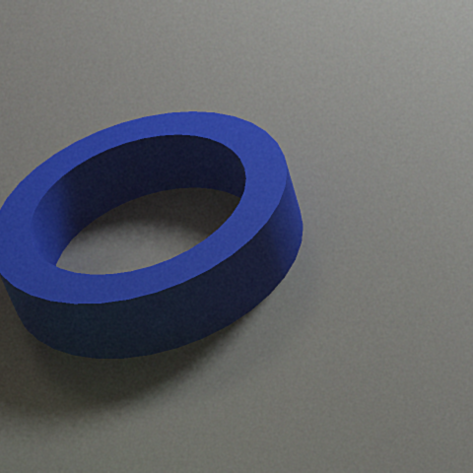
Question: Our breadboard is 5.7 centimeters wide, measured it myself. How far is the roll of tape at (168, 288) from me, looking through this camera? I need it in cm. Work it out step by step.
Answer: Actual size ≈ 10.0 cm
Edge pixels: (5, 287), (291, 184)
Size in pixels = √((291 − 5)² + (287 − 184)²) = 304 px
Focal length ≈ 1590 px
Depth = focal length × actual size / size in pixels = 1590 × 10.0 / 304 = 52.3 cm
